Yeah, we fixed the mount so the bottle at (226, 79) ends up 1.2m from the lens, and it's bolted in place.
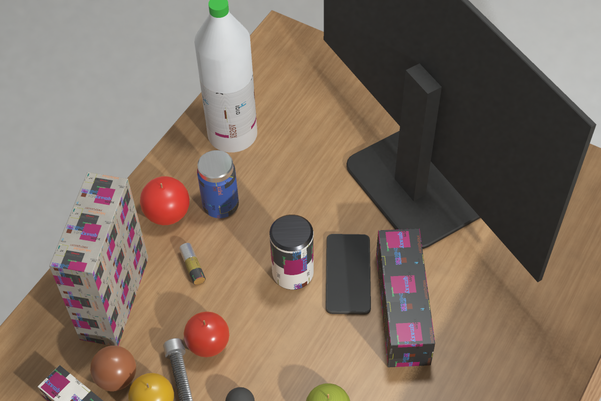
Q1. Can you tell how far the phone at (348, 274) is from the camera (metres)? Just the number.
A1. 1.2

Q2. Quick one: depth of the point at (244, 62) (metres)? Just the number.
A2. 1.19

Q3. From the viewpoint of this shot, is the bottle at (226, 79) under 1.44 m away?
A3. Yes

